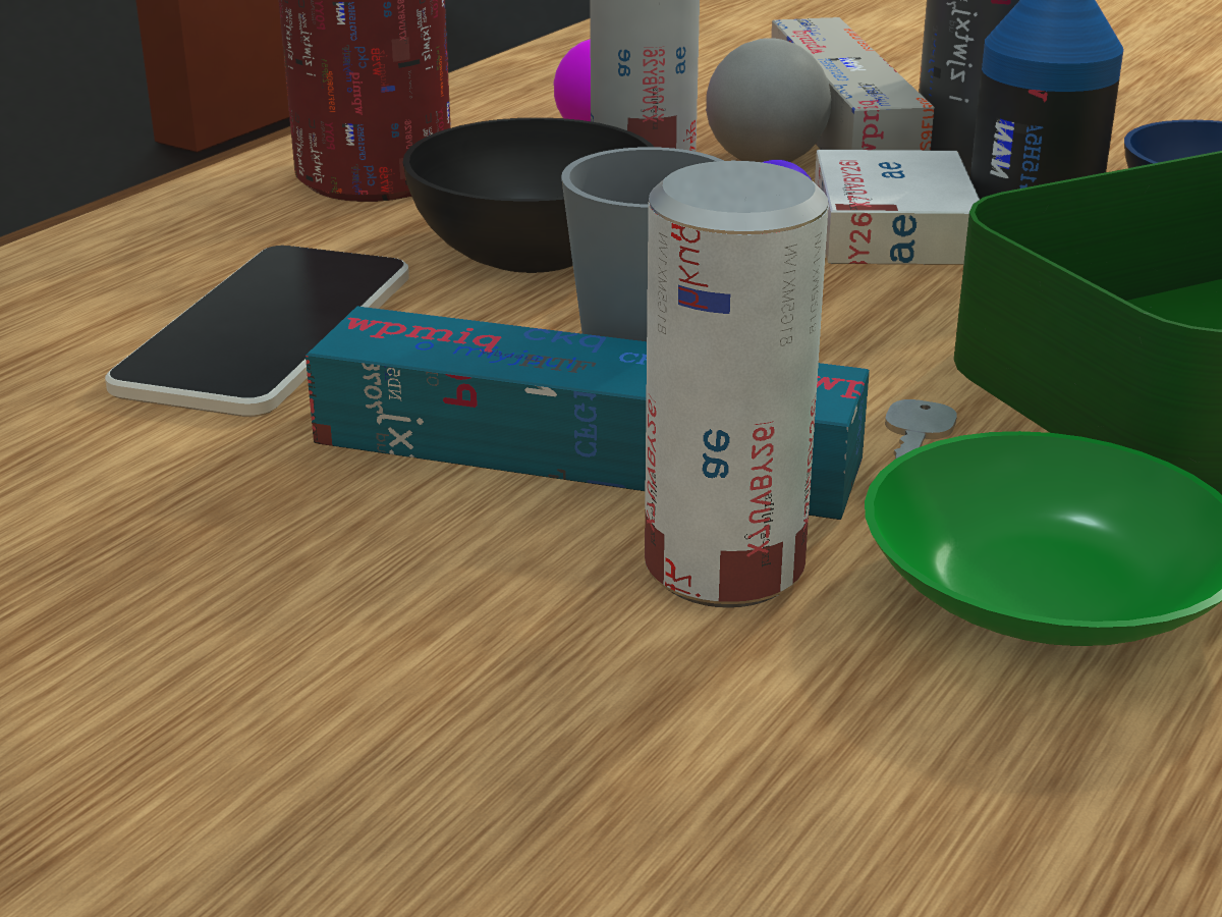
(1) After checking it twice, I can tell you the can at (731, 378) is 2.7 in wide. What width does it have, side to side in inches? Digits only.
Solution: 2.7
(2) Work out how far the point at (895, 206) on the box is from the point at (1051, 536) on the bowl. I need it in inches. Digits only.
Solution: 13.6
